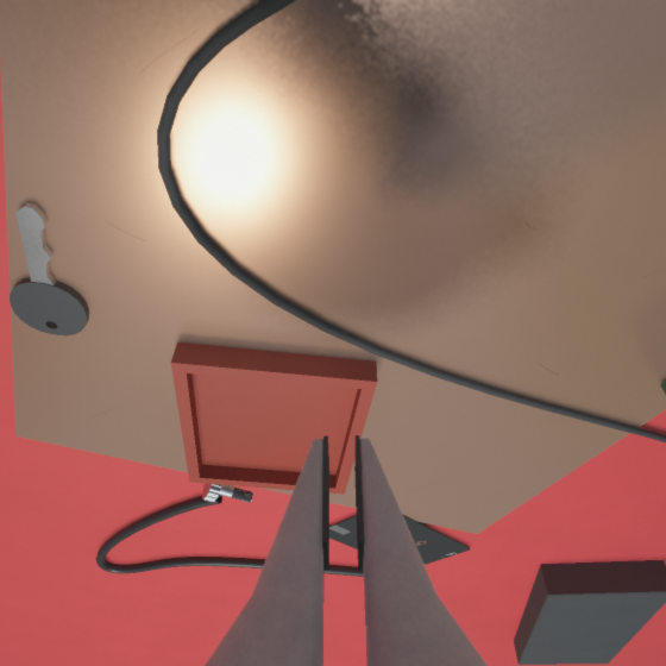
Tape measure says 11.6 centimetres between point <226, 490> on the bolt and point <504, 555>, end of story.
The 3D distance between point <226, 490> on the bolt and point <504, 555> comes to 11.6 centimetres.
